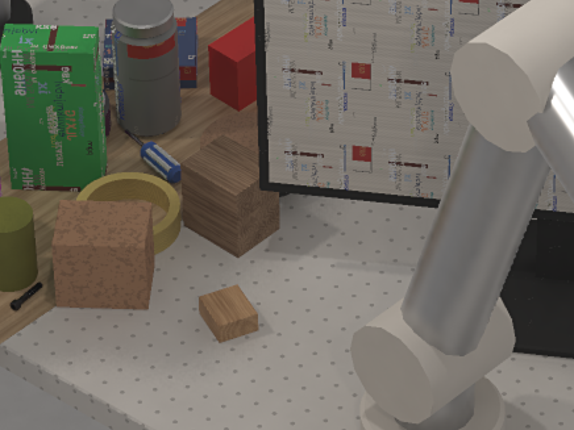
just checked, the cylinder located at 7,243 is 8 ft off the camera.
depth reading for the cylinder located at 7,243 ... 8 ft
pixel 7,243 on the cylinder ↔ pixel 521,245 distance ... 1 ft
